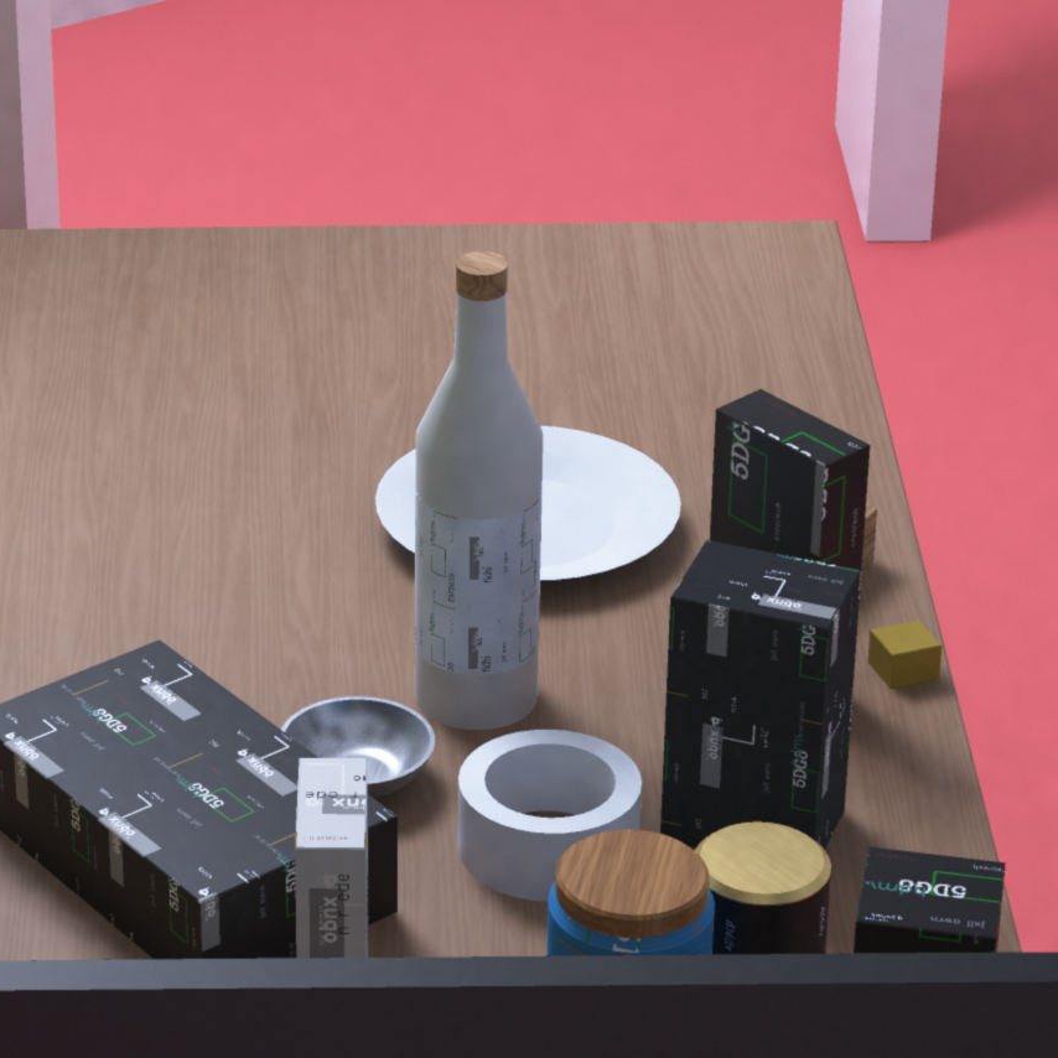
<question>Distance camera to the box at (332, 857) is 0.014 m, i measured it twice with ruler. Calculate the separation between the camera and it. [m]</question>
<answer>That 0.014 m doesn't fit this picture. I'd estimate 2.11 m.</answer>
